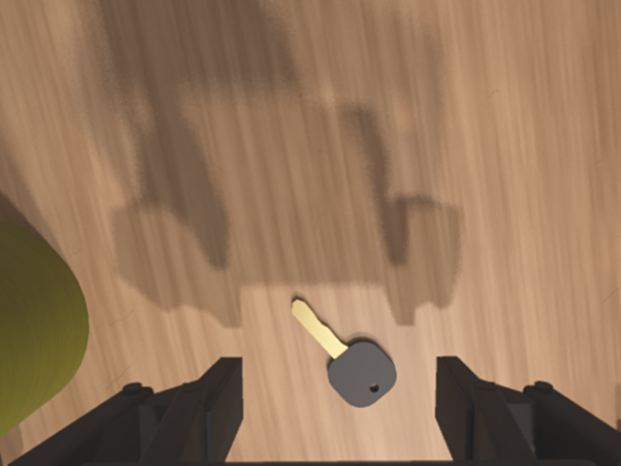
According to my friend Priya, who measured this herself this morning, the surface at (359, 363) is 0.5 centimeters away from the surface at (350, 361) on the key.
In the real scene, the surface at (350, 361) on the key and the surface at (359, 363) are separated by 0.5 centimeters, point to point.
